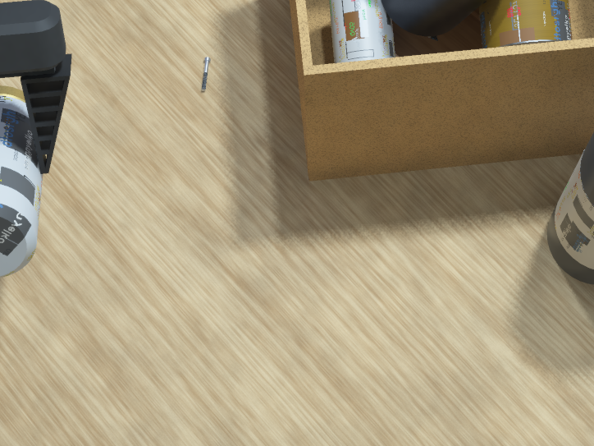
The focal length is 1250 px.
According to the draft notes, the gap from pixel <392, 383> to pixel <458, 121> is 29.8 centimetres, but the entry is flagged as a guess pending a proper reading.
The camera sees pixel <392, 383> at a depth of 105.5 centimetres.
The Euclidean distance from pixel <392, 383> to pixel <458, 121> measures 22.7 centimetres.
